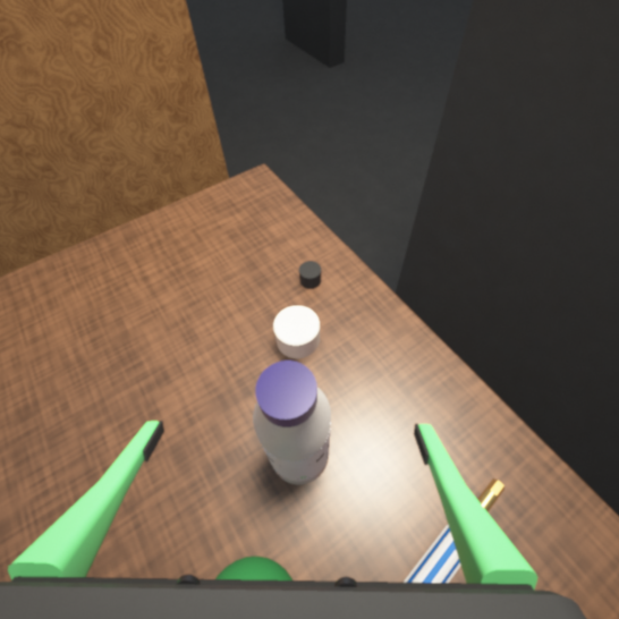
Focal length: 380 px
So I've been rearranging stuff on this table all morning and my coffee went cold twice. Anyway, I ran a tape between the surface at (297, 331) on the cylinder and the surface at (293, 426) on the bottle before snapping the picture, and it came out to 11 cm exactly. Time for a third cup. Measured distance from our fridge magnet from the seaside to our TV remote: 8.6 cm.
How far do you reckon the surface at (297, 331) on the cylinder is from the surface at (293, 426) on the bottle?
11 cm

